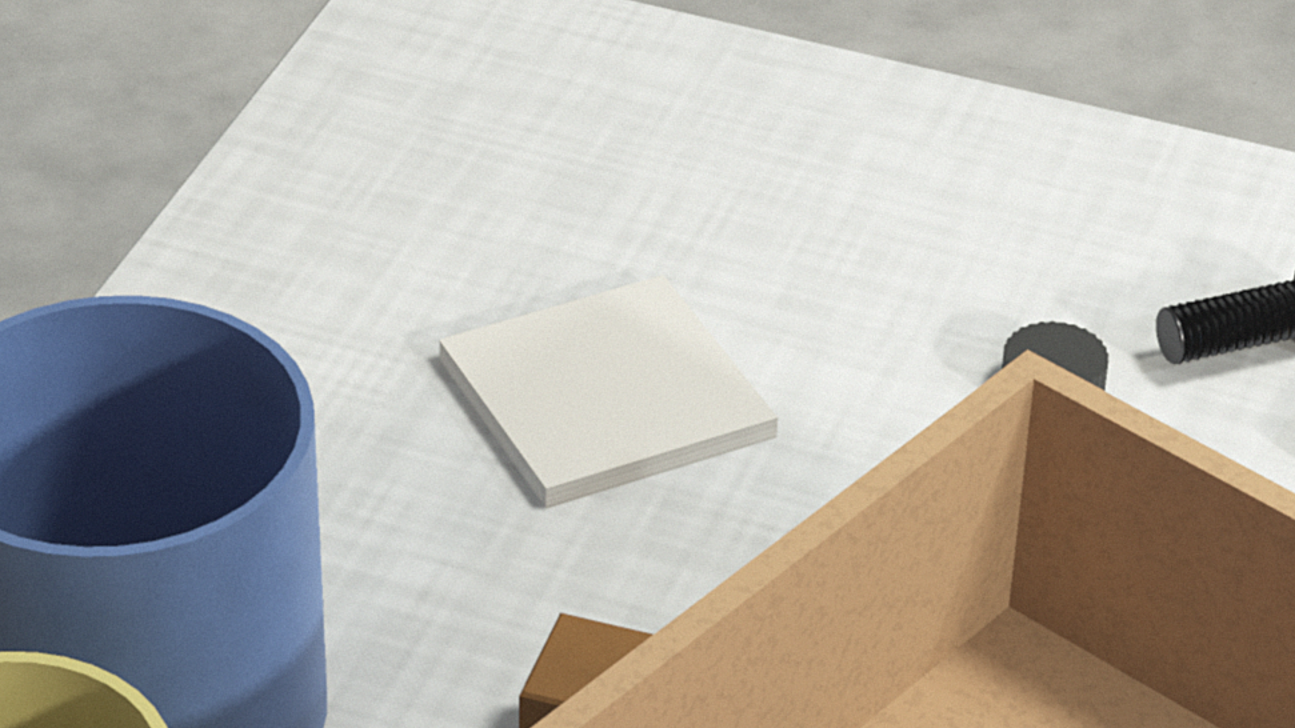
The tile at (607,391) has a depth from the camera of 100.1 cm.
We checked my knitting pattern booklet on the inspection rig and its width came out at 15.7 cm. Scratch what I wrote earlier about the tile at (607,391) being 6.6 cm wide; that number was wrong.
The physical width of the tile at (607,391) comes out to 6.8 cm.
